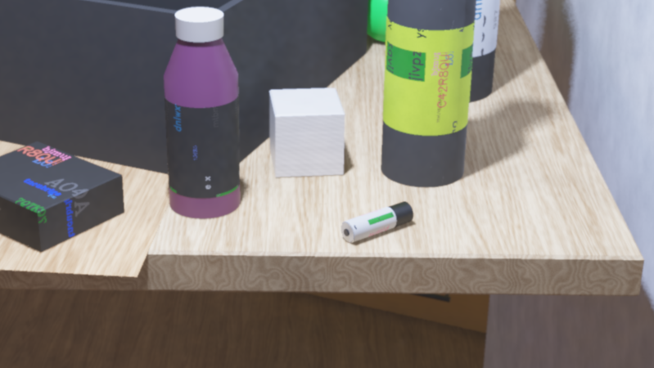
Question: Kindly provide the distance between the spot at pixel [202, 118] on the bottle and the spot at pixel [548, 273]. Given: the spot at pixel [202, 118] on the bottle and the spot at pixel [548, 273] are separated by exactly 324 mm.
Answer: 324 mm

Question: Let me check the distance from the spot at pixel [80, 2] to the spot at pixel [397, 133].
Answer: ~318 mm

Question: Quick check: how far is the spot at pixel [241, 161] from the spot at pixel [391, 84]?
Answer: ~174 mm

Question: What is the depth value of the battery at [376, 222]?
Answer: ~1026 mm

